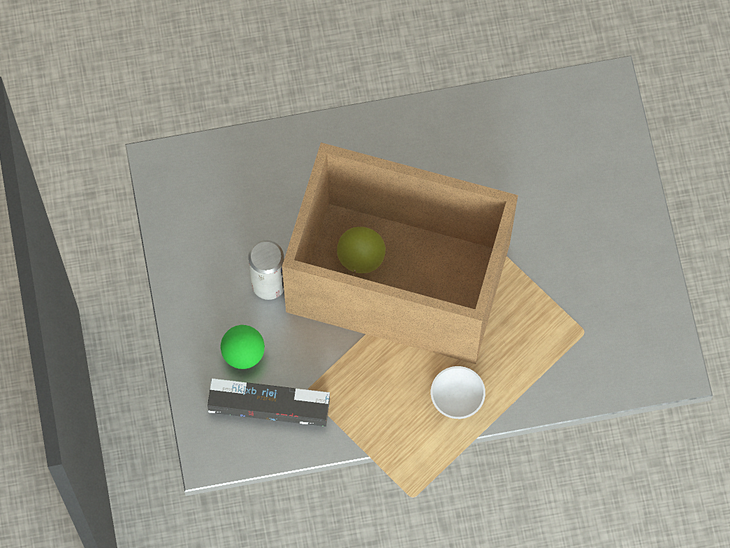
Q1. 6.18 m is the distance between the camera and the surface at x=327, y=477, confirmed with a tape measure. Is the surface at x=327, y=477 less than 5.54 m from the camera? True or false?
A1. false

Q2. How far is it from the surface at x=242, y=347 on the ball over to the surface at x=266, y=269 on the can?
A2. approximately 0.16 m

